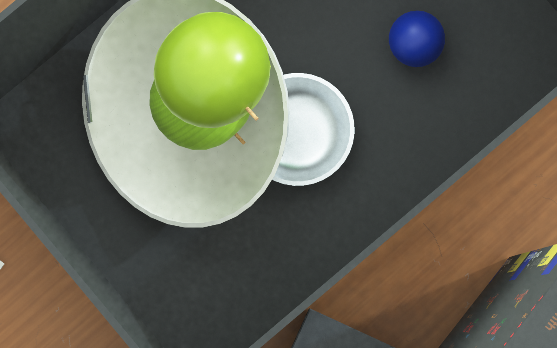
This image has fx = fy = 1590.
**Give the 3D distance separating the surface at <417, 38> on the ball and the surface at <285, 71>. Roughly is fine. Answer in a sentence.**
My estimate is 10 cm.

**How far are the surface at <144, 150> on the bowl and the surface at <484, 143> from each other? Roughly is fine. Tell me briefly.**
About 24 cm, straight-line.

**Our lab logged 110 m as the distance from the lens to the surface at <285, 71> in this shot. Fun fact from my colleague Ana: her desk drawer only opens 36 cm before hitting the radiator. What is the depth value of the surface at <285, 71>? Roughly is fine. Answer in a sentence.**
I think there's been a mix-up: it looks like 114 cm, not 110 m.

